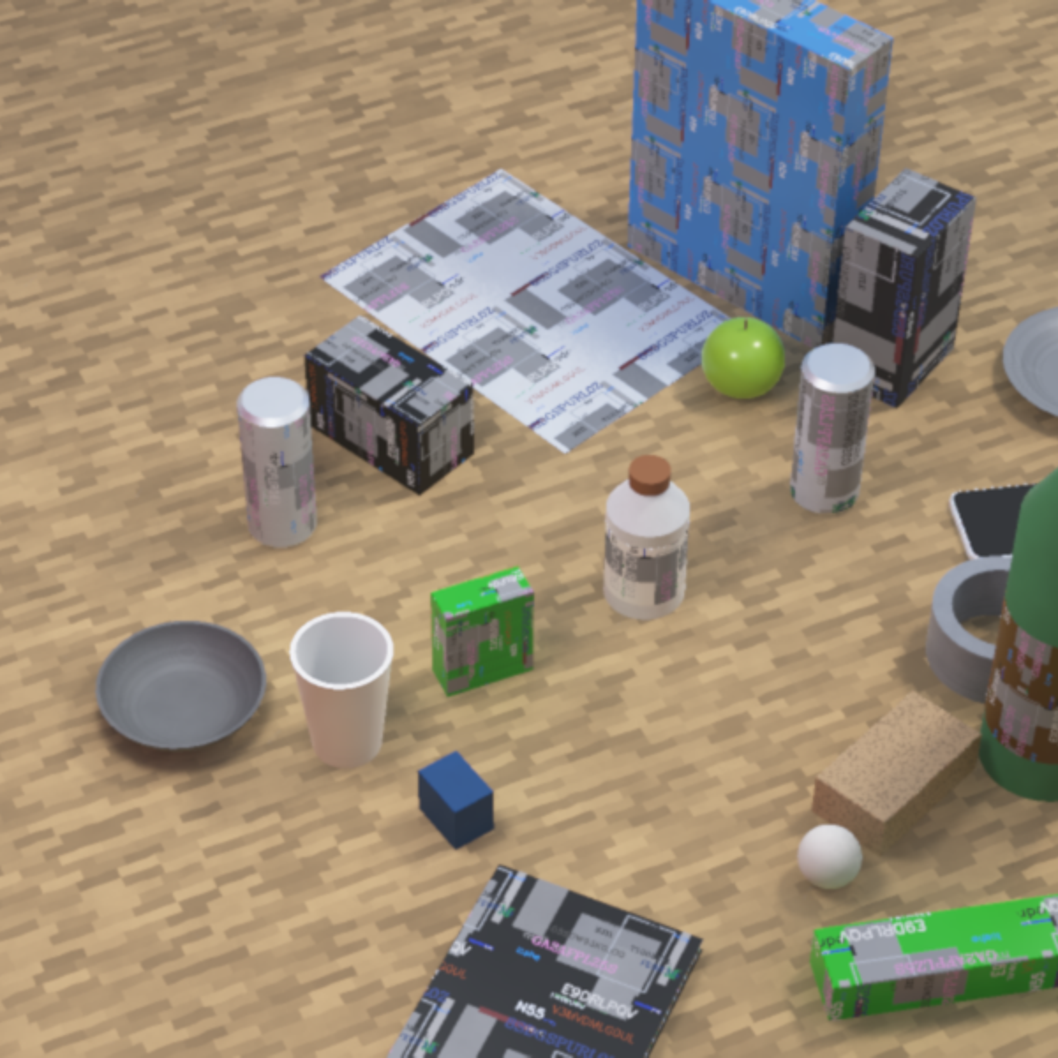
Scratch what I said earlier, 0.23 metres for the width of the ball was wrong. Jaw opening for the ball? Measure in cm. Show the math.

Distance ≈ 189.0 cm
Edges: (797, 856), (861, 856)
Apparent size = 861 − 797 = 64 px
Focal length ≈ 2830 px
Real size = distance × apparent size / focal length = 189.0 × 64 / 2830 = 4.3 cm
